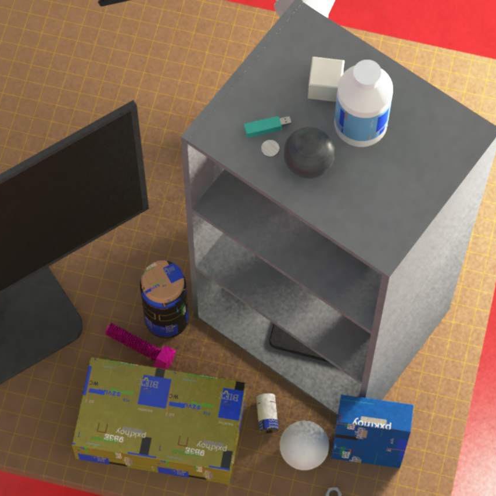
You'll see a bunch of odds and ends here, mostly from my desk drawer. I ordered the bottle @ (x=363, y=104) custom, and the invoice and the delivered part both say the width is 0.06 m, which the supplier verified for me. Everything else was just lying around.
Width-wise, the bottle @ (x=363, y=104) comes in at 0.06 m.
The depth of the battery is 2.65 m.
